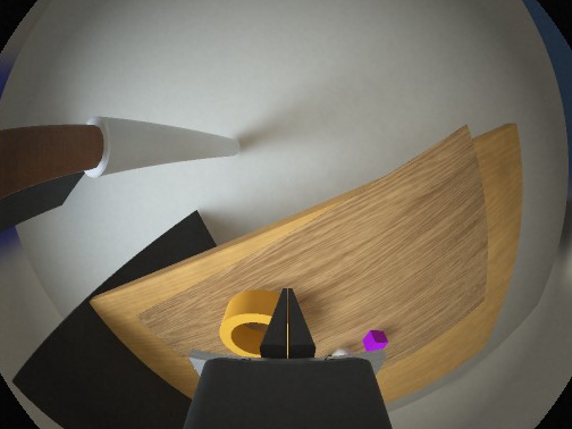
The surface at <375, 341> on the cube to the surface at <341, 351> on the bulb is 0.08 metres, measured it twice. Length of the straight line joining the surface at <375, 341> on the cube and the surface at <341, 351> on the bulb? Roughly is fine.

0.08 metres.

